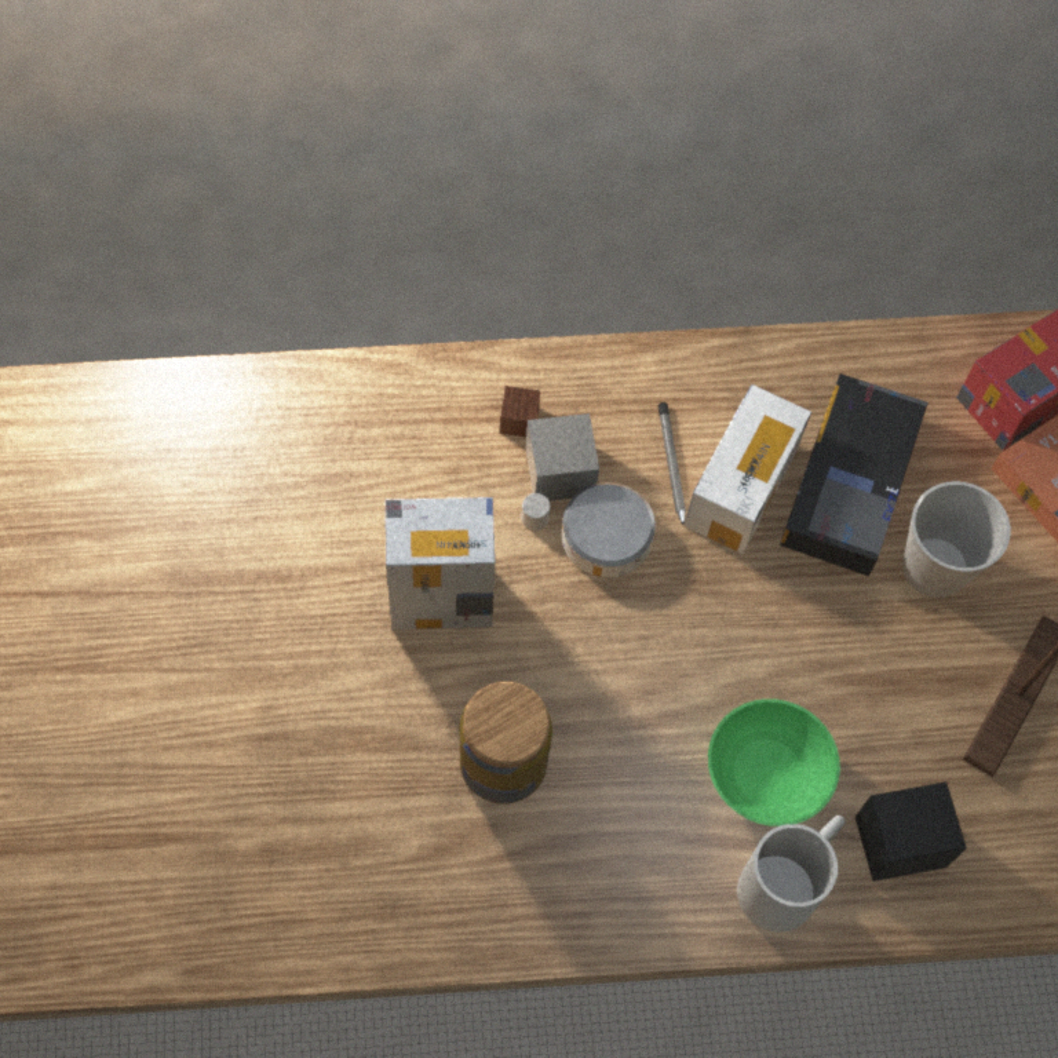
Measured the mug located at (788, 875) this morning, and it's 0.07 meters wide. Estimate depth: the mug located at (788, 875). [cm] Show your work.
Real size: about 7.0 cm, as given
Edge pixels: (758, 846), (830, 889)
Size in pixels = sqrt((830 - 758)^2 + (889 - 846)^2) = 84 px
Focal length: about 1840 px
Depth = focal length * real size / size in pixels = 1840 * 7.0 / 84 = 153.3 cm
